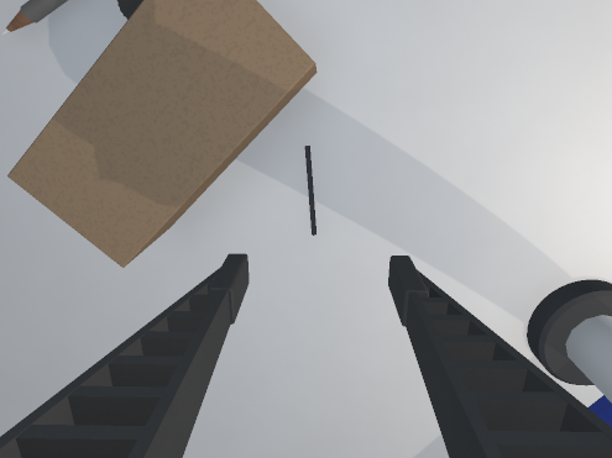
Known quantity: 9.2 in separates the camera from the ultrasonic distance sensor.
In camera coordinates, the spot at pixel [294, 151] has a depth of 10.2 in.
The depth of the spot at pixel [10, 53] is 9.6 in.
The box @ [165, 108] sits 7.3 in from the camera.
